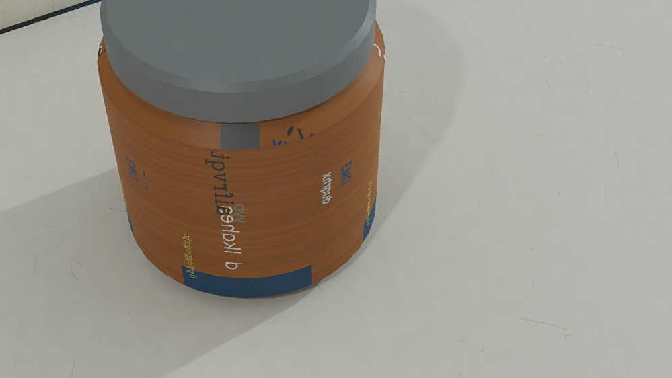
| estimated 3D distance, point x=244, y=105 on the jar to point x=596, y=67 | 20 cm |
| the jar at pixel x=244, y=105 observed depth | 27.4 cm |
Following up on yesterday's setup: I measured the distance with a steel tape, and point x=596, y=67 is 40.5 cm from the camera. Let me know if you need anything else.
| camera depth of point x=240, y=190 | 28.2 cm |
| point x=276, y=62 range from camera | 26.5 cm |
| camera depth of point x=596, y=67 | 40.5 cm |
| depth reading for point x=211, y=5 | 28.1 cm |
